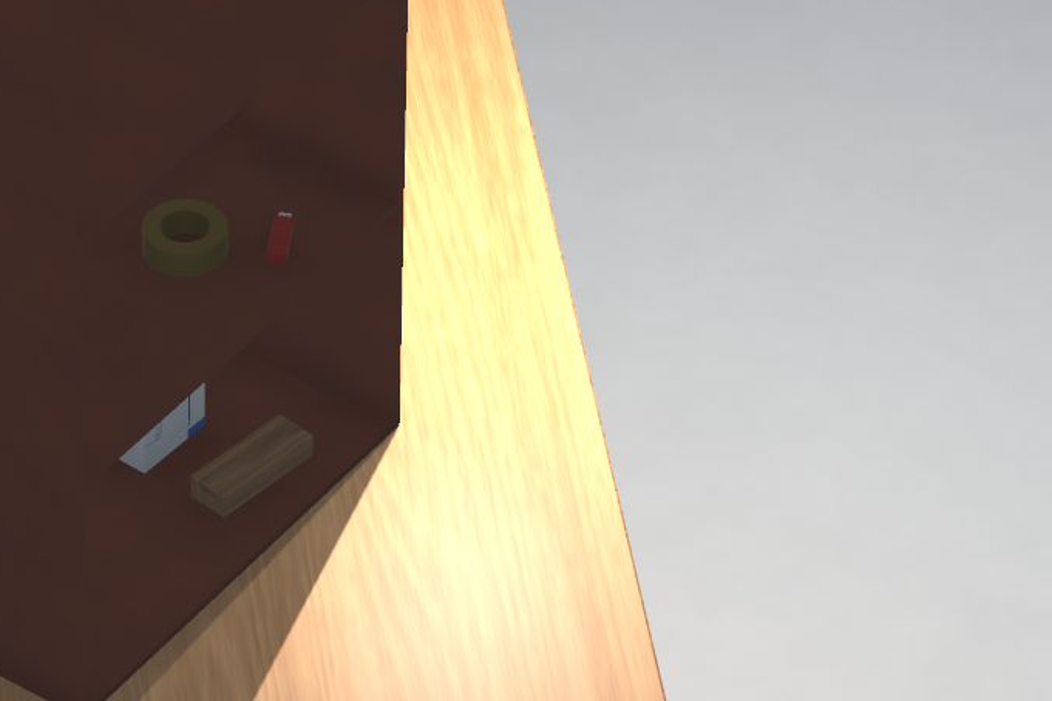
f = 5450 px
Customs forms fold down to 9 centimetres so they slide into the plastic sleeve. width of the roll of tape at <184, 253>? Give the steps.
Depth ≈ 345.3 cm
Endpoints: (142, 237), (227, 237)
Apparent size = 227 − 142 = 85 px
Physical size = depth × apparent size ÷ focal length = 345.3 × 85 ÷ 5450 = 5.4 cm
